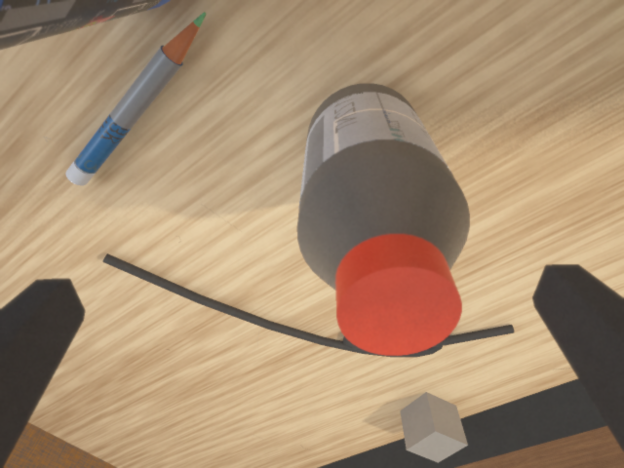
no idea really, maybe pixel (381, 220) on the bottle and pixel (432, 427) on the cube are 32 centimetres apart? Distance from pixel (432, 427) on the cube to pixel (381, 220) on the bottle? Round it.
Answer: Estimated: 23 centimetres.
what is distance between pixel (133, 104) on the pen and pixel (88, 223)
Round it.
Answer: Straight line: 8 centimetres.
